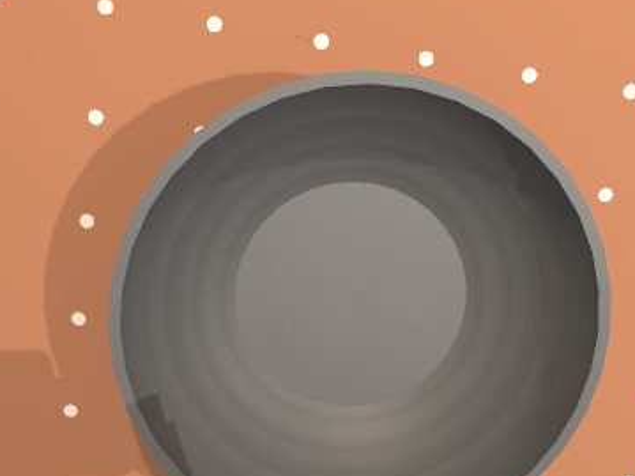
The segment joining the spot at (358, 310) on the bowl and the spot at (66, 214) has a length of 88mm.
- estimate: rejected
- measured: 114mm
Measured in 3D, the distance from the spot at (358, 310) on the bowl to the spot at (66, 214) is 114mm.
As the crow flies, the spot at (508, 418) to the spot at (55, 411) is 174mm.
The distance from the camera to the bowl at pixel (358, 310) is 300mm.
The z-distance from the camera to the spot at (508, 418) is 287mm.
